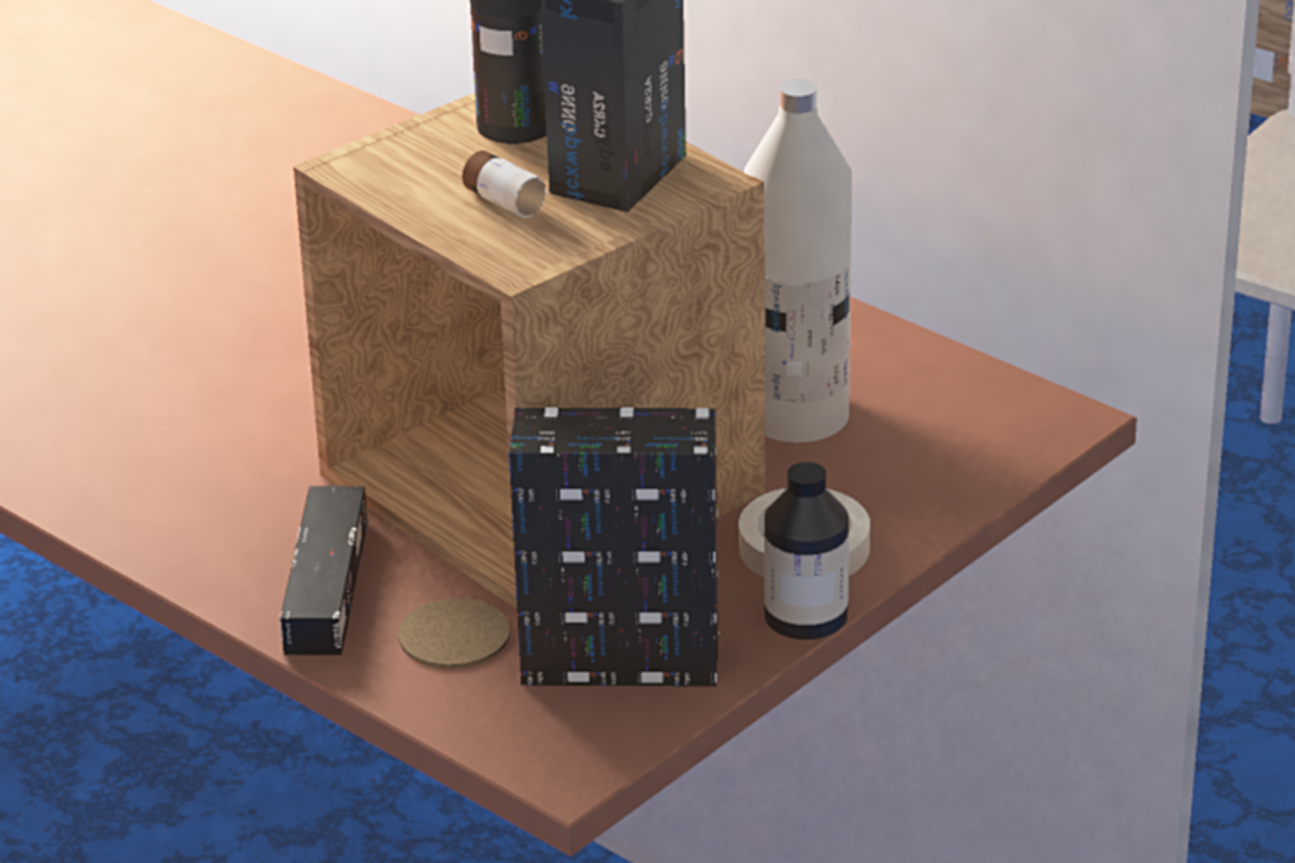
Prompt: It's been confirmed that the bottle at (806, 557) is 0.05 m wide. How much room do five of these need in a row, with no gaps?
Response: 0.25 m

